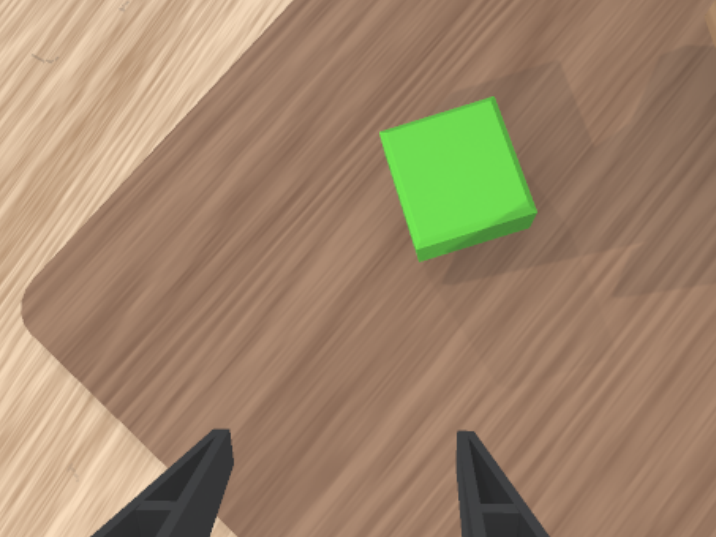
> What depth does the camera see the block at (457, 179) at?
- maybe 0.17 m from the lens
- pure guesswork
0.119 m
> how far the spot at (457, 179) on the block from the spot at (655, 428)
0.065 m
